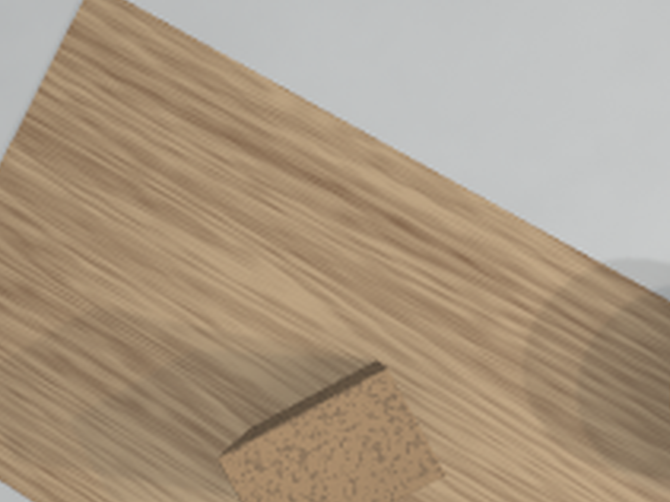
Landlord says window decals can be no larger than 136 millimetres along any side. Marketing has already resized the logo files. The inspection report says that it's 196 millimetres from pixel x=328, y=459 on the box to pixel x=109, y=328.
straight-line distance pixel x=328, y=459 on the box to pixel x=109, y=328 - 196 millimetres
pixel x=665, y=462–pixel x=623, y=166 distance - 176 millimetres
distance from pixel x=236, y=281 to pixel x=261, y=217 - 43 millimetres
